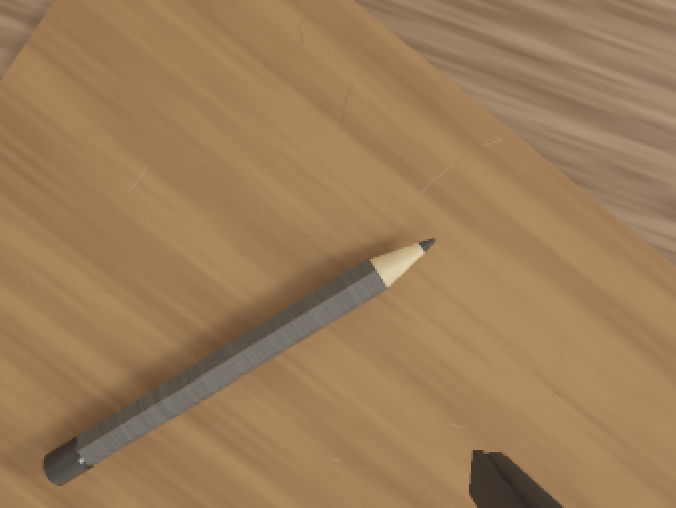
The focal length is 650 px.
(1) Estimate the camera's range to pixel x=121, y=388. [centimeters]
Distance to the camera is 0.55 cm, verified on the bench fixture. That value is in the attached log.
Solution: 0.55 cm can't be right. It looks like about 16.8 cm.
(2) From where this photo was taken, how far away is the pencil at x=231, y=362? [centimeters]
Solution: about 16.1 cm
